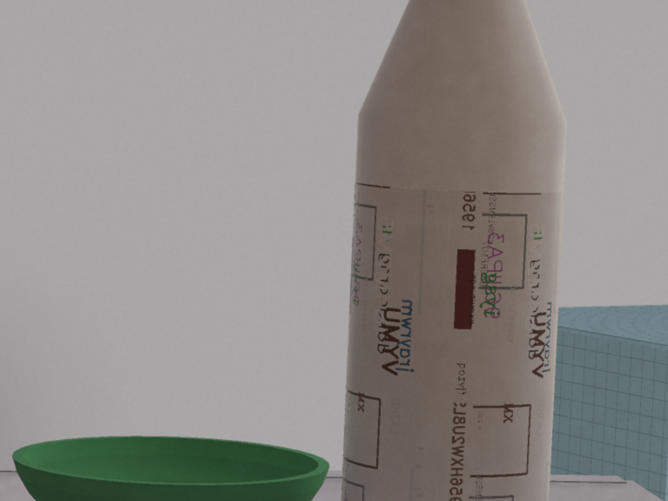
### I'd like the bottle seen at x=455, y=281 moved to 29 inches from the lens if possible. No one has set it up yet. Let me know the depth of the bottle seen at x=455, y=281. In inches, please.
27.2

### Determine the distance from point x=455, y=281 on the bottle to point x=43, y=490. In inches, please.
5

